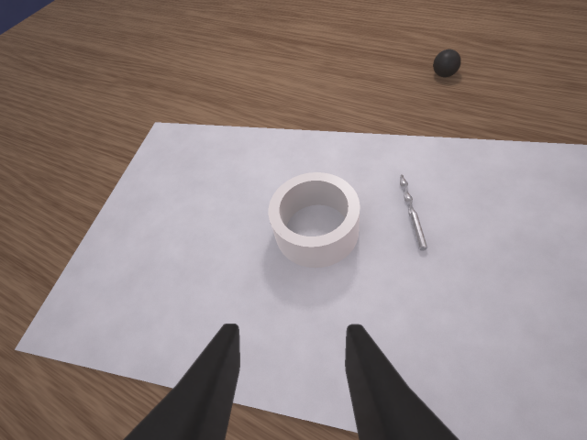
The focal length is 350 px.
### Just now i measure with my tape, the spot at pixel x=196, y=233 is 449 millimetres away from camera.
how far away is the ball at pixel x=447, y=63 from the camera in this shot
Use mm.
approx. 530 millimetres

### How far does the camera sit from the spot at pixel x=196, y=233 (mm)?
449 millimetres

